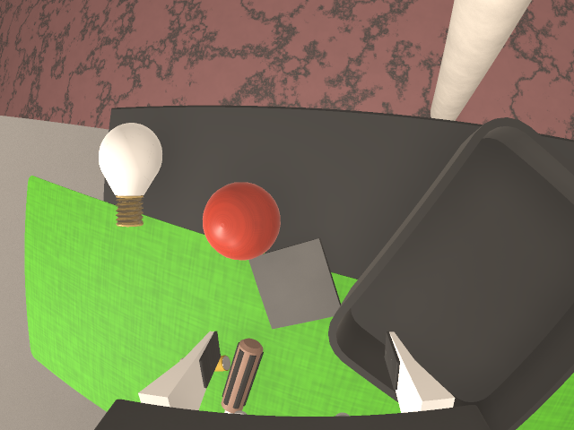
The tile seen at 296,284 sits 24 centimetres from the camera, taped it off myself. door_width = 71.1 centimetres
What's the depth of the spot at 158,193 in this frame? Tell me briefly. 27.7 centimetres from the camera.
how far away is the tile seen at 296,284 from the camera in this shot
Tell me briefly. That's 24 centimetres.
